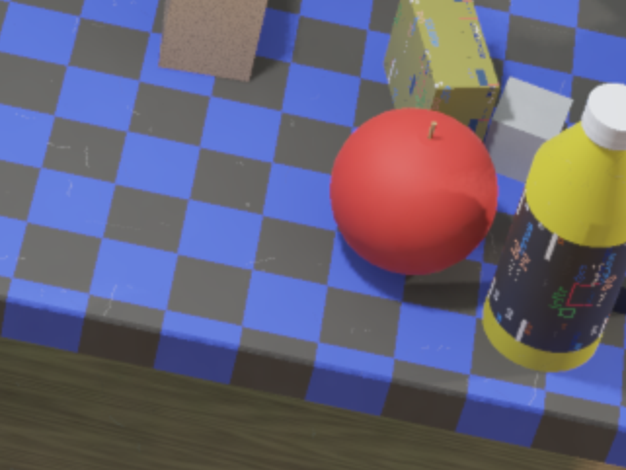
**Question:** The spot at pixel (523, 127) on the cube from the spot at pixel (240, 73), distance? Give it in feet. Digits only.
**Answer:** 0.5

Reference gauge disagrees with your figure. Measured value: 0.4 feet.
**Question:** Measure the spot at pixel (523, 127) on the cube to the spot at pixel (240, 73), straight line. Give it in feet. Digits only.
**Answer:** 0.4

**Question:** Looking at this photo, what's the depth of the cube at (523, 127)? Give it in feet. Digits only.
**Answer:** 3.9

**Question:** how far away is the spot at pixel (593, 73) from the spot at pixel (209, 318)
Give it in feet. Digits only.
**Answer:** 0.8

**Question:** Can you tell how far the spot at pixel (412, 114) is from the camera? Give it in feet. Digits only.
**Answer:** 3.8

